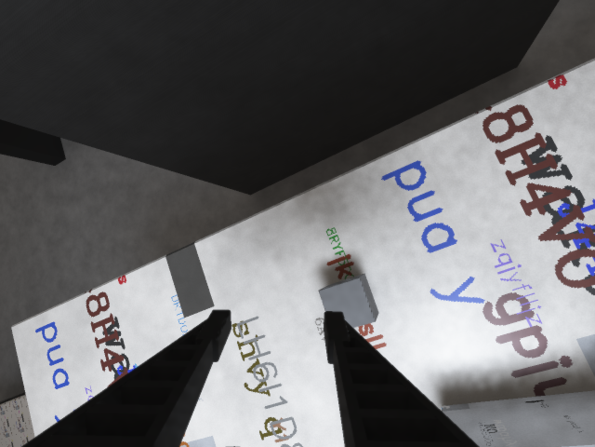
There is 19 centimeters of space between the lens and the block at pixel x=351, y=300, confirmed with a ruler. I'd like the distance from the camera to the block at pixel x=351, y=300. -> 19 centimeters
